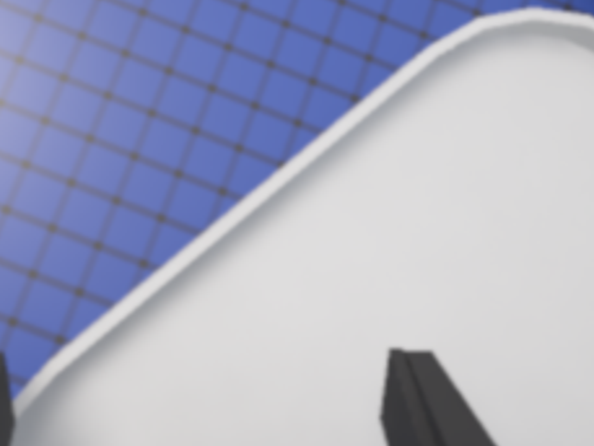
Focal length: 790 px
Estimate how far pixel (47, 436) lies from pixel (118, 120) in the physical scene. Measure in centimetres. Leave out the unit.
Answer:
6.6
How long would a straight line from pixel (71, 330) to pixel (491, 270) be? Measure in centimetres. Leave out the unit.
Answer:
9.1
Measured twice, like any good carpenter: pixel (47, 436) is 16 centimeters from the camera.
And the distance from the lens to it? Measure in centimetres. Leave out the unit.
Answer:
16
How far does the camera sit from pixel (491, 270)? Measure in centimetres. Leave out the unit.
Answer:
18.6
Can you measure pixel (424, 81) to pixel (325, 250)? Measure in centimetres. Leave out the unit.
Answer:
4.6
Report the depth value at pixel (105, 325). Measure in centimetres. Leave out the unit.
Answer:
15.5
